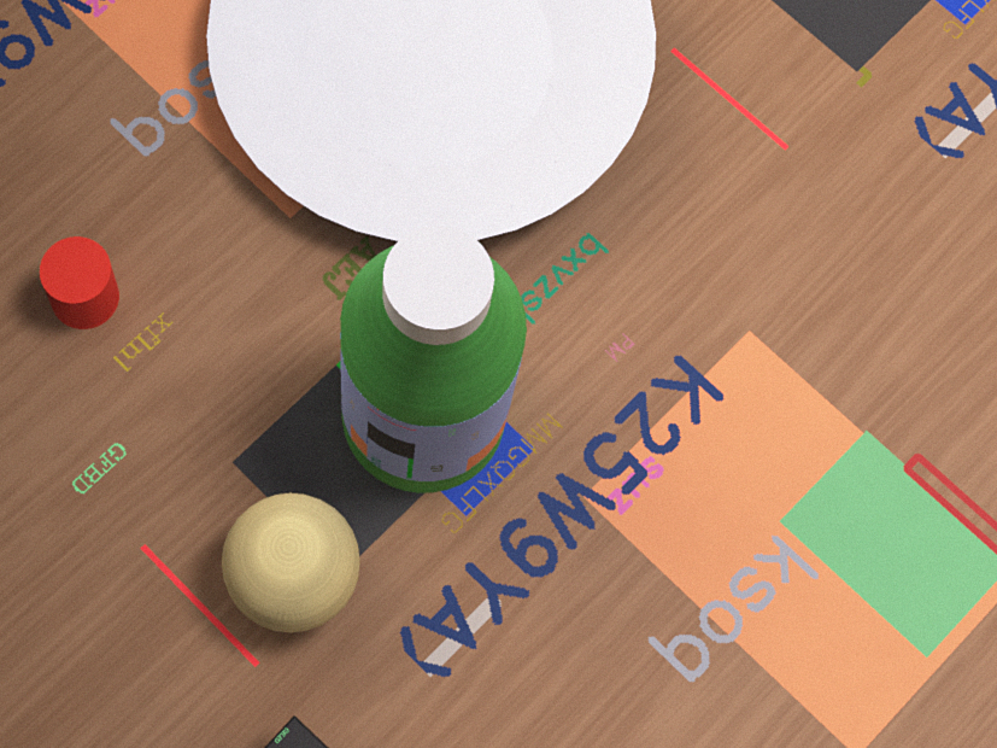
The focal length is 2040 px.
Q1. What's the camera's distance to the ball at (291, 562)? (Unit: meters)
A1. That's 0.61 metres.

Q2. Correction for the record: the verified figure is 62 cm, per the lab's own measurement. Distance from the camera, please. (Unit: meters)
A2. That's given as 0.62 metres.

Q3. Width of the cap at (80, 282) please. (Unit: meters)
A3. 0.022 metres

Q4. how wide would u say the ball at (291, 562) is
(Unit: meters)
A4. 0.042 metres

